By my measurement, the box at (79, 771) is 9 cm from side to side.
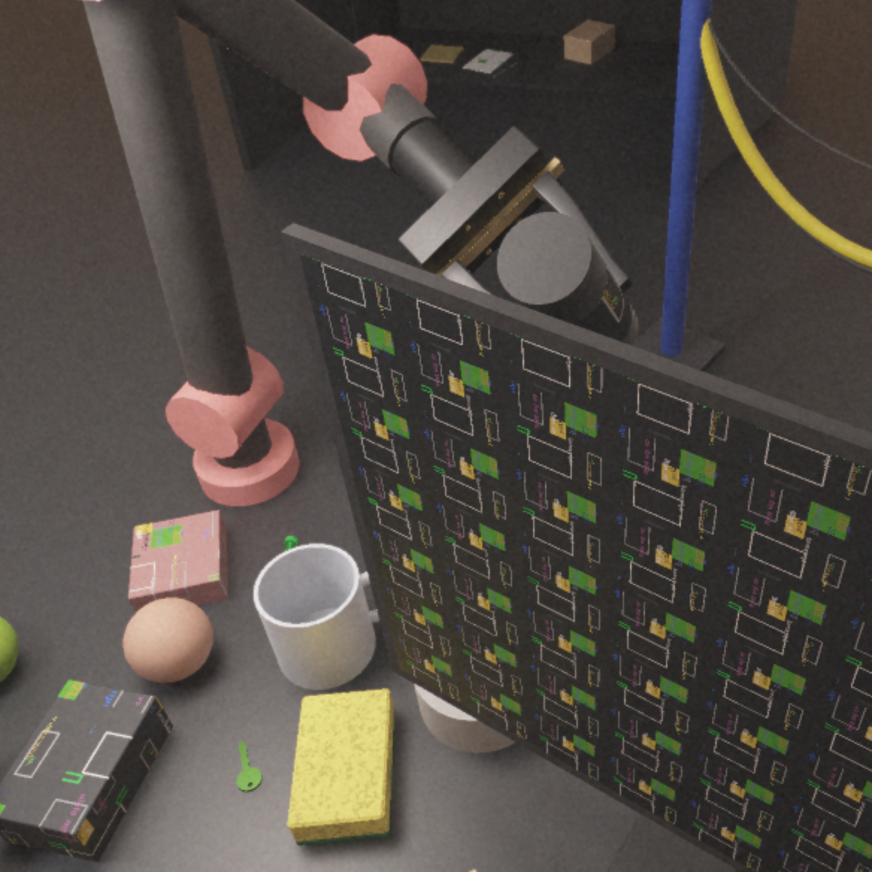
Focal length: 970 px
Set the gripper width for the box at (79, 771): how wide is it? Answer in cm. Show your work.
Actual size ≈ 9.0 cm (your figure)
So the width is 9.0 cm.
